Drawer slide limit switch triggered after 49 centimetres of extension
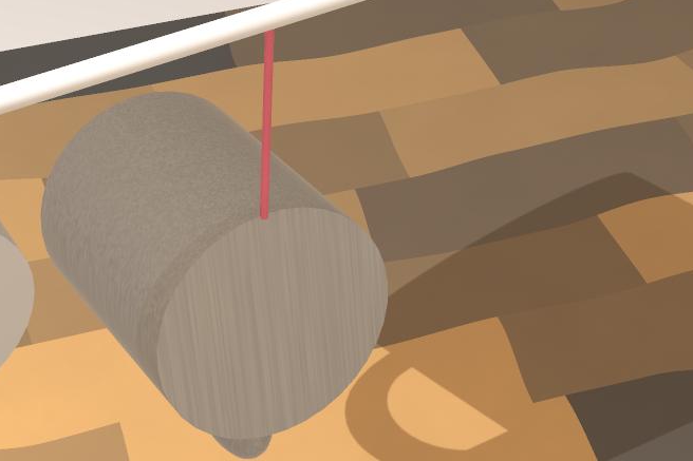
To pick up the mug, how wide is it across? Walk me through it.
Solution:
Distance from the camera ~ 56.0 cm
Edge pixels: (117, 339), (306, 181)
Apparent span = sqrt((306 - 117)**2 + (339 - 181)**2) = 246 px
Focal length ~ 1840 px
True span = distance from the camera * apparent span / focal length = 56.0 * 246 / 1840 = 7.5 cm
